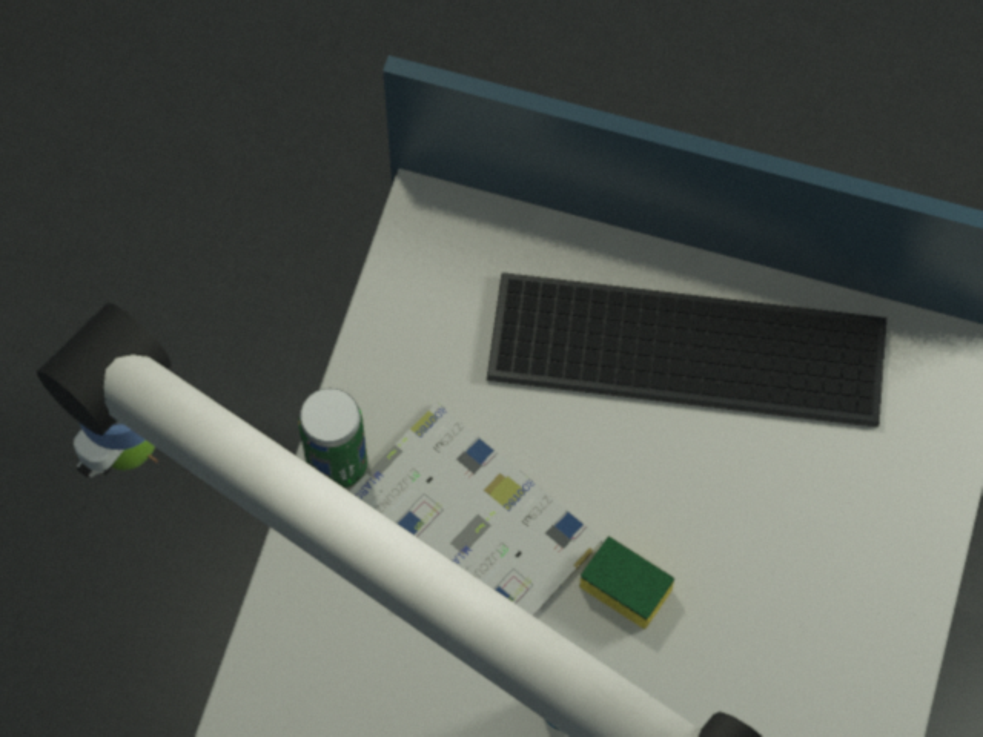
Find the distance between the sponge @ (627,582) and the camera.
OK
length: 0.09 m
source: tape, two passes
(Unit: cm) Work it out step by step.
Physical span: about 9.0 cm (as stated)
Edge pixels: (591, 559), (661, 604)
Span in the image = sqrt((661 - 591)^2 + (604 - 559)^2) = 83 px
Focal length: about 2360 px
Distance = focal length * physical span / span in the image = 2360 * 9.0 / 83 = 255.9 cm
